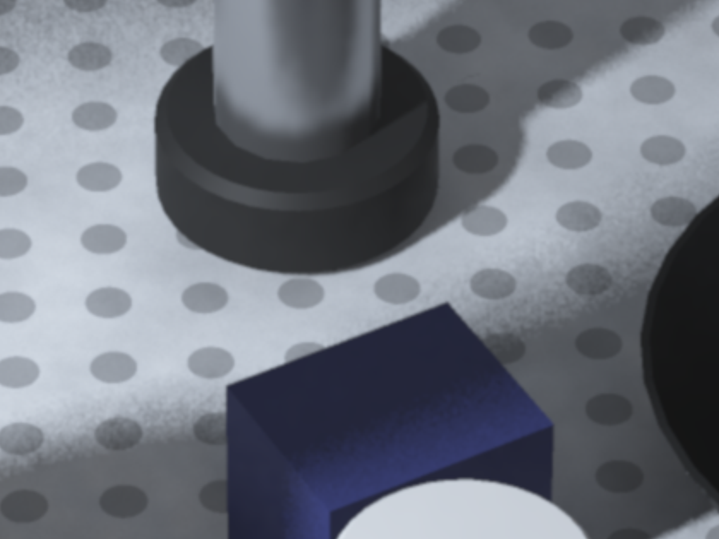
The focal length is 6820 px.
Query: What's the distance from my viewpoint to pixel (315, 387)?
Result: 2.09 m.
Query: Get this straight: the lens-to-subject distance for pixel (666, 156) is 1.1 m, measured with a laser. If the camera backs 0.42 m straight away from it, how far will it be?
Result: 1.52 m.
